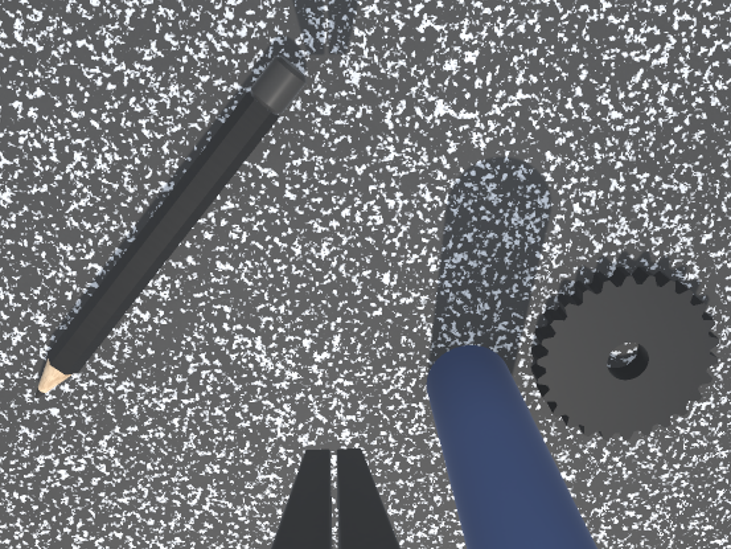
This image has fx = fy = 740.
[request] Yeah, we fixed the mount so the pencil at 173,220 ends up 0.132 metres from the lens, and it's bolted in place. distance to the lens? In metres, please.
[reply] 0.132 metres.
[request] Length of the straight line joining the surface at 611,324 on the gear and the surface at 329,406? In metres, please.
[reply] Approx. 0.058 metres.
